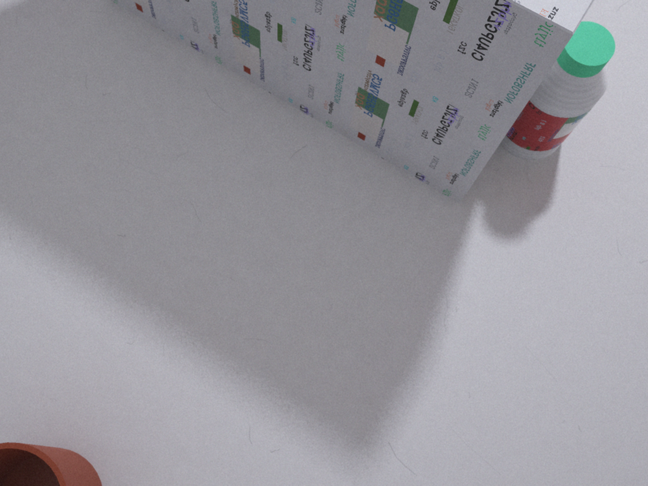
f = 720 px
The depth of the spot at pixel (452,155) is 45.8 centimetres.
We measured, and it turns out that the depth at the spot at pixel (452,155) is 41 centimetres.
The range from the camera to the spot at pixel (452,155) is 41 centimetres.
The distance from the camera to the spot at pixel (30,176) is 44.4 centimetres.
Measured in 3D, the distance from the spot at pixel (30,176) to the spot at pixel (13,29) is 11 centimetres.
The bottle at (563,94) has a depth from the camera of 39.9 centimetres.
